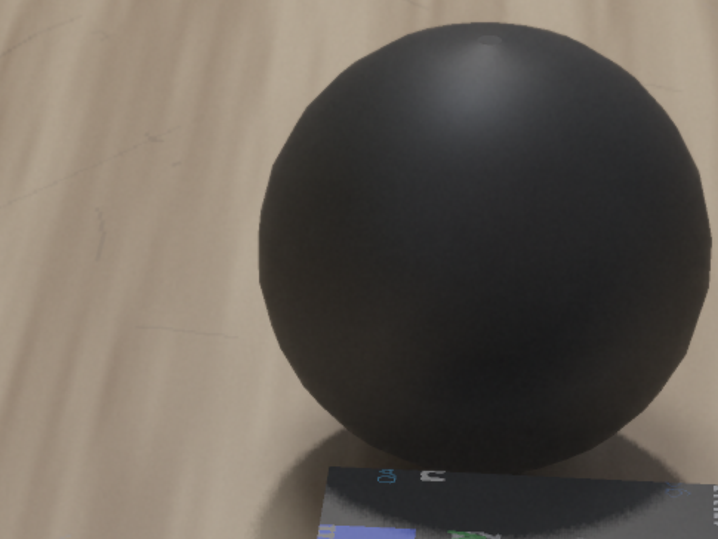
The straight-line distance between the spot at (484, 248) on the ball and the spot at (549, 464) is 28 mm.
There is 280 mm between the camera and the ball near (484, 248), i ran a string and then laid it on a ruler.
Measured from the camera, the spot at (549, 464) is 297 mm away.
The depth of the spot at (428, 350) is 283 mm.
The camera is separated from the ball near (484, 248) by 280 mm.
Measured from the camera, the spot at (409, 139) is 283 mm away.
